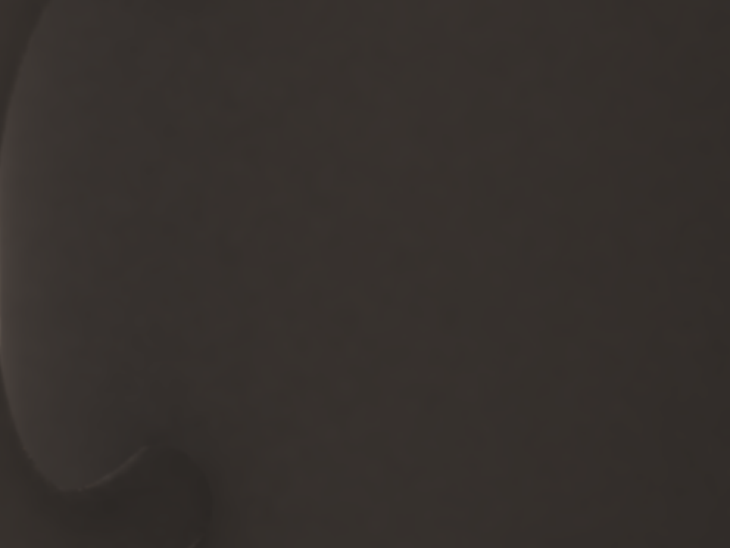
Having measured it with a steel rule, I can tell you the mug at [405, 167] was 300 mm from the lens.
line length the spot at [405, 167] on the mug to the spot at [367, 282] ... 11 mm
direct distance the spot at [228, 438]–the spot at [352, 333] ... 16 mm
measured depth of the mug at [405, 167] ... 300 mm
